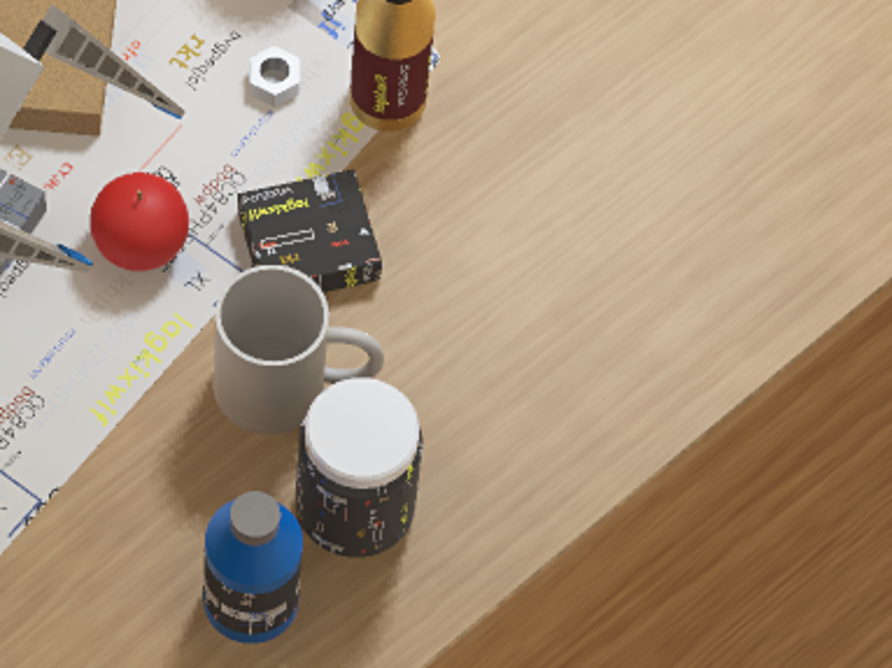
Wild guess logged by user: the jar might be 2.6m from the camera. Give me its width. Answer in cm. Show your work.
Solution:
Distance from the camera ≈ 293.5 cm
Edge pixels: (299, 463), (418, 471)
Size in pixels = √((418 - 299)² + (471 - 463)²) = 119 px
Focal length ≈ 4820 px
Actual size = distance from the camera × size in pixels / focal length = 293.5 × 119 / 4820 = 7.2 cm
